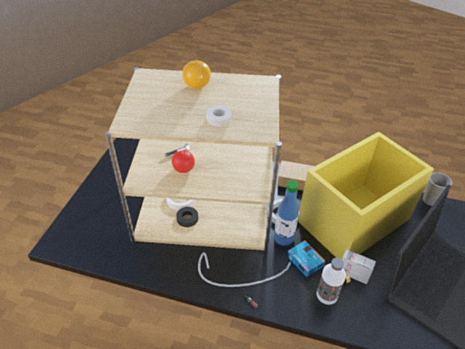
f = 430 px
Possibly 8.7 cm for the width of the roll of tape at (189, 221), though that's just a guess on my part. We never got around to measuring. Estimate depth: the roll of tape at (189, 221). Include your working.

Real span: about 6.7 cm
Endpoints: (176, 217), (197, 217)
Span in pixels = 197 - 176 = 21 px
Depth = focal length * real span / span in pixels = 430 * 6.7 / 21 = 137.2 cm
